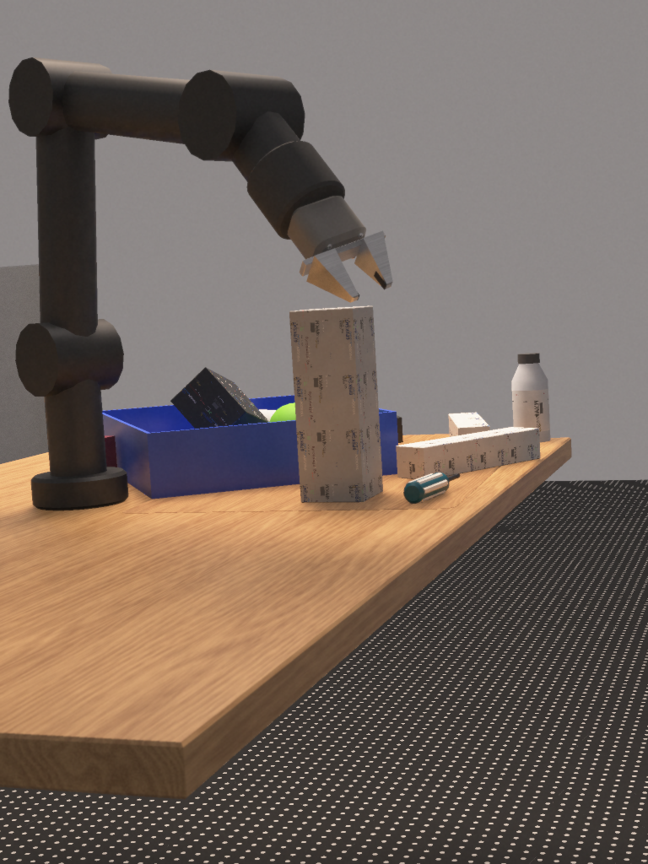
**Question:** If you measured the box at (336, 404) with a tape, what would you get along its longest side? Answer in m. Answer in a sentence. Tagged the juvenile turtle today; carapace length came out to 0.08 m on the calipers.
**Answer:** Along its longest axis, the box at (336, 404) measures 0.2 m.

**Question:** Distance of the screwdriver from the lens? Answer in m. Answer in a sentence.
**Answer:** Seen from the camera, the screwdriver lies at a depth of 1.4 m.

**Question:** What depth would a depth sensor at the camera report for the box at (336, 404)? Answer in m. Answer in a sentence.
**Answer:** The range from the camera to the box at (336, 404) is 1.43 m.

